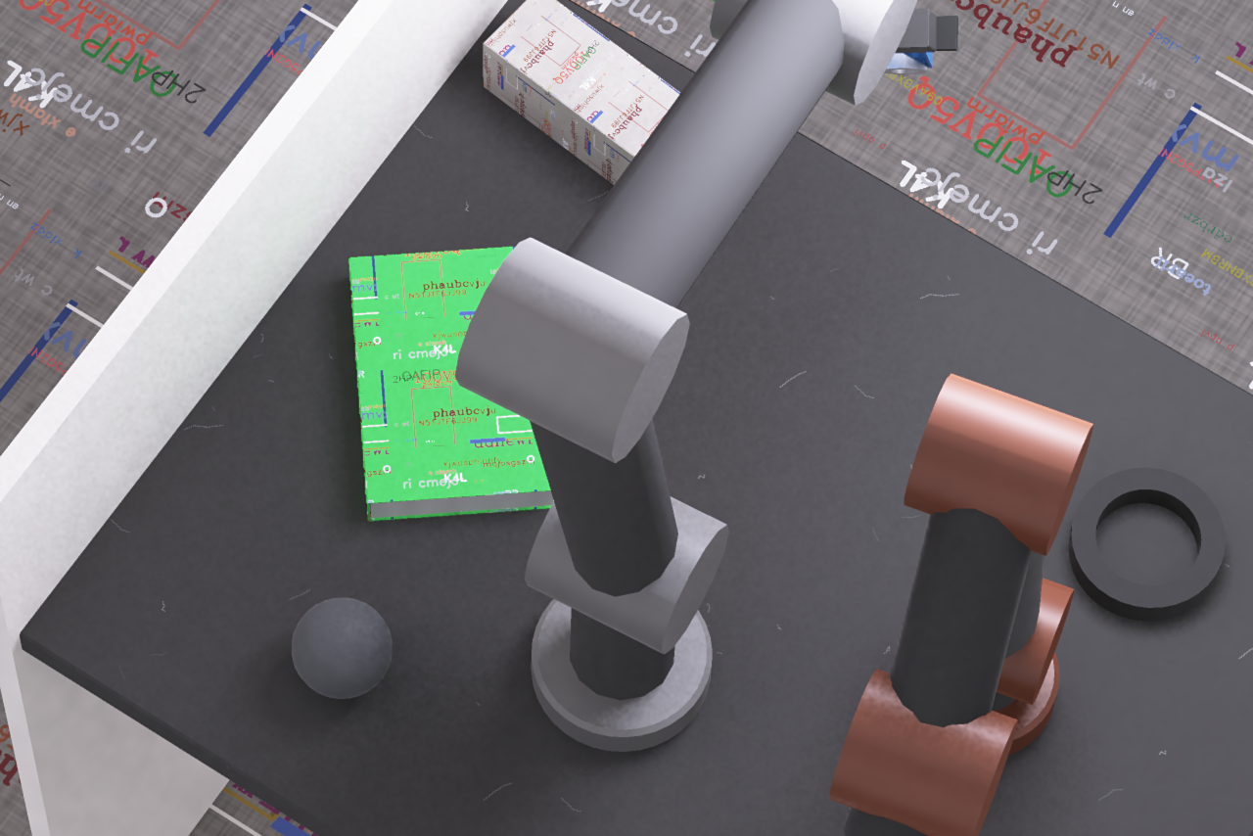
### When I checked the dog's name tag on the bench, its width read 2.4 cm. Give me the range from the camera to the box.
393 cm.

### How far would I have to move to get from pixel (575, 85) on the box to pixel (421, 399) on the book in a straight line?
27 cm.

